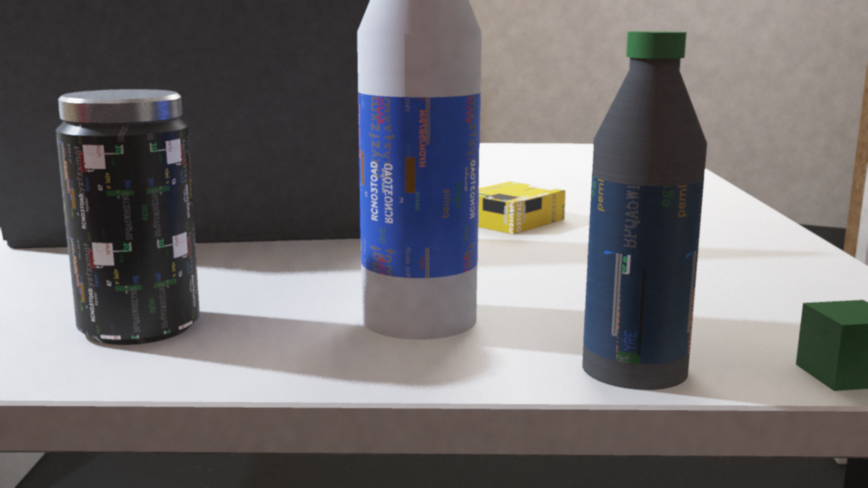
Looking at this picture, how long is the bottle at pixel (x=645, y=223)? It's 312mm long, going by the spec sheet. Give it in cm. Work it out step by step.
True span = 31.2 cm (given)
No estimate is needed, so the answer is 31.2 cm.
